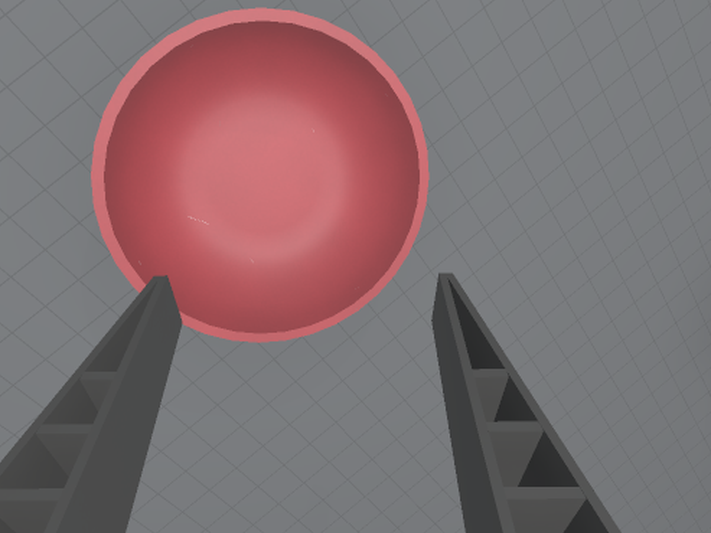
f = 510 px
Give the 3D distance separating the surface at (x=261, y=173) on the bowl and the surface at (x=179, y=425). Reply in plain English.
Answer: Just about 3.8in.
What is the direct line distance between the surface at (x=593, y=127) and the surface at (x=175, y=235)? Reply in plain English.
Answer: It's about 6.2in.
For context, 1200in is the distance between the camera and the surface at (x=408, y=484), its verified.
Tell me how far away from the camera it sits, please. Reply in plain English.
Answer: 1200in can't be right. It looks like about 9in.
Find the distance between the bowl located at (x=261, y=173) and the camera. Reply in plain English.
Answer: The depth is 6.3in.
